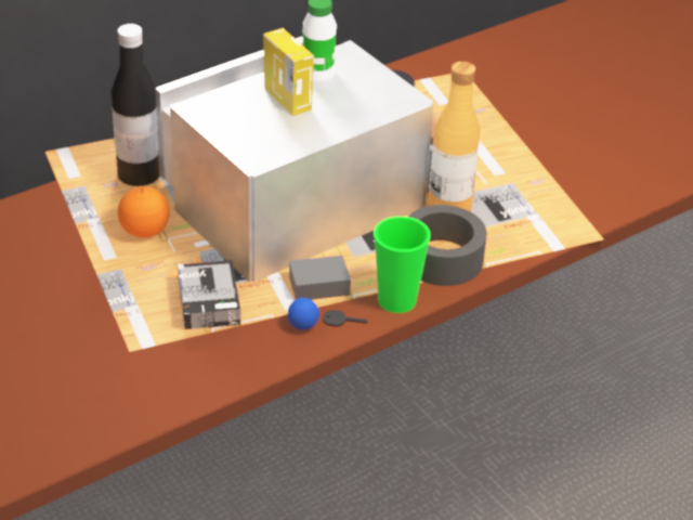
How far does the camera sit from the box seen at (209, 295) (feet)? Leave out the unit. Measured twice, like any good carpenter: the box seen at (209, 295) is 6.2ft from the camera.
6.2
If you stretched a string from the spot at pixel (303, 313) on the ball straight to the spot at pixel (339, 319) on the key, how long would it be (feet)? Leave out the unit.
0.2
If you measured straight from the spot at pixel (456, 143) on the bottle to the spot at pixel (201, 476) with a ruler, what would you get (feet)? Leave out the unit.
3.8
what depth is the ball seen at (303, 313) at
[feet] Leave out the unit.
6.1
